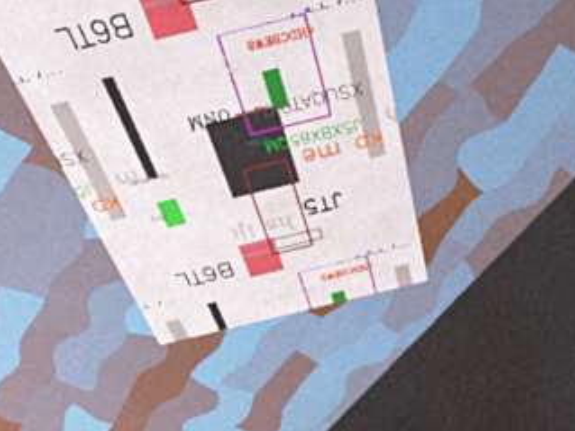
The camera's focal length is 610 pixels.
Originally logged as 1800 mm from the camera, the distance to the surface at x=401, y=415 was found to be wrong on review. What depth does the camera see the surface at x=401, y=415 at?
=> 1822 mm
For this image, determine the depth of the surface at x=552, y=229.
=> 1471 mm
